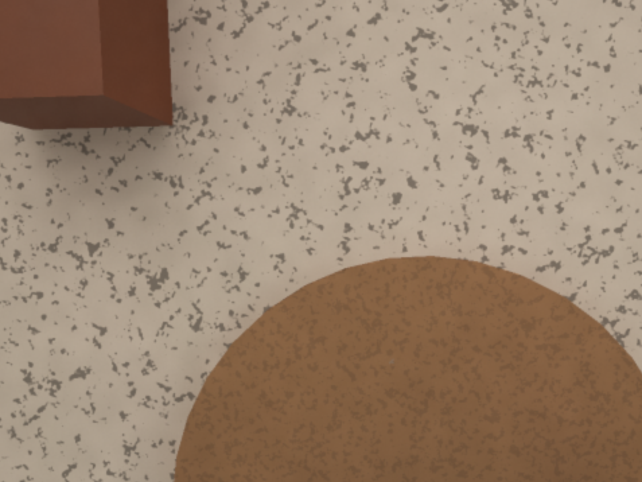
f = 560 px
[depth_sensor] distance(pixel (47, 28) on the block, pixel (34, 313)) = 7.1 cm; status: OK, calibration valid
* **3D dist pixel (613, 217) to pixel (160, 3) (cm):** 11.5
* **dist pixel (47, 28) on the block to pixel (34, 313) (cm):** 7.1
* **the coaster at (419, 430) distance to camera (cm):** 12.8
